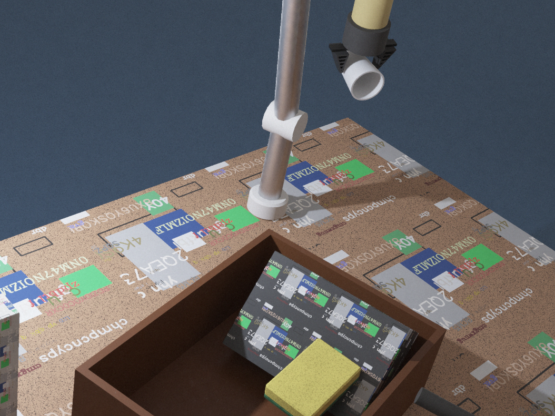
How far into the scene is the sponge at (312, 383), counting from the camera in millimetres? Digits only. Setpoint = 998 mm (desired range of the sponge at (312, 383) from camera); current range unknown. 1140
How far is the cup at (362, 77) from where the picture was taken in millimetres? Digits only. 1760
